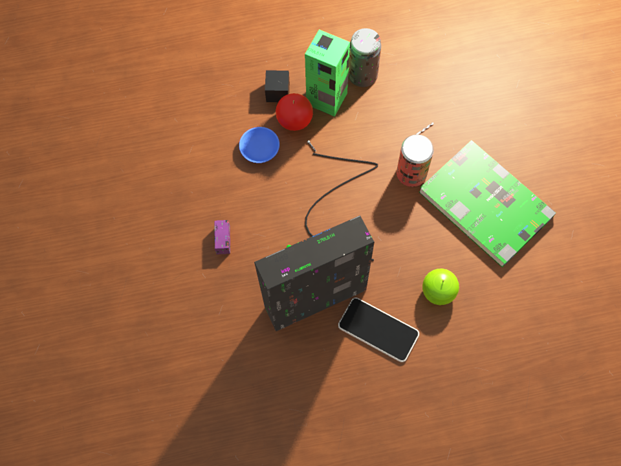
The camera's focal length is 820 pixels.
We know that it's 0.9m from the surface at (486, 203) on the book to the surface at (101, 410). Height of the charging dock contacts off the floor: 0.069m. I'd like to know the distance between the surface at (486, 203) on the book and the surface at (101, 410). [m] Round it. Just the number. 0.9
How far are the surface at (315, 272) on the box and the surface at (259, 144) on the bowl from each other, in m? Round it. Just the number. 0.5
